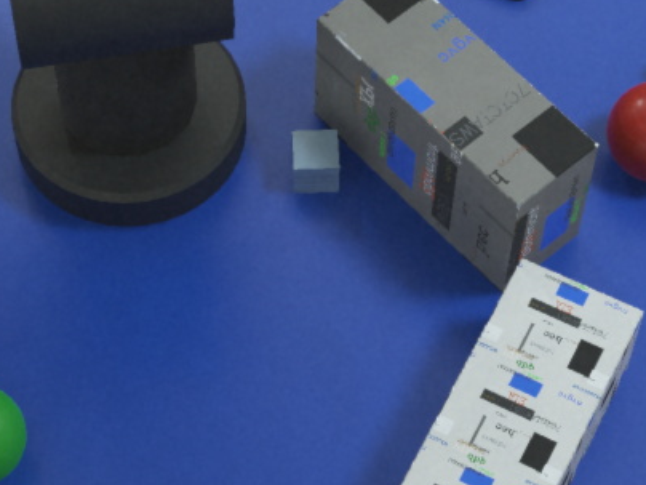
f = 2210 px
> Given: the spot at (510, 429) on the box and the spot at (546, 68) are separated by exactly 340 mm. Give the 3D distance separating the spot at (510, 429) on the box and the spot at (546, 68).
340 mm
